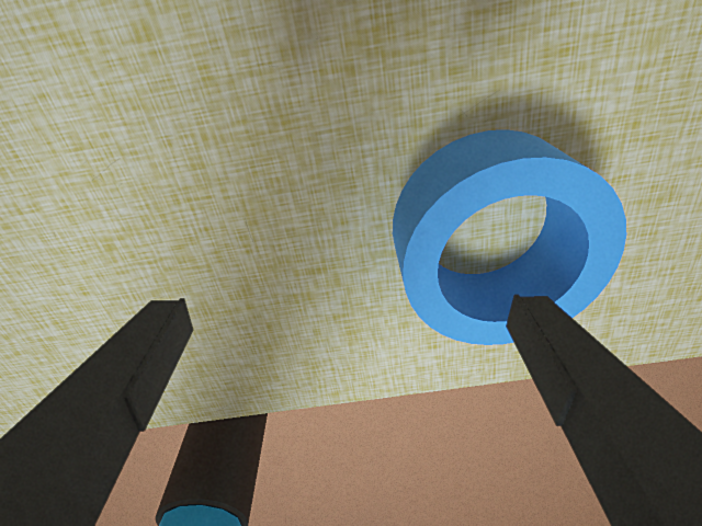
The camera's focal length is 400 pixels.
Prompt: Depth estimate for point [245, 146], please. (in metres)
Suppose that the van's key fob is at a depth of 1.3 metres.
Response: 0.215 metres.

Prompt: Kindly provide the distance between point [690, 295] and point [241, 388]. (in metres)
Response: 0.336 metres.

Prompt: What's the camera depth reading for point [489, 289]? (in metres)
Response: 0.249 metres.

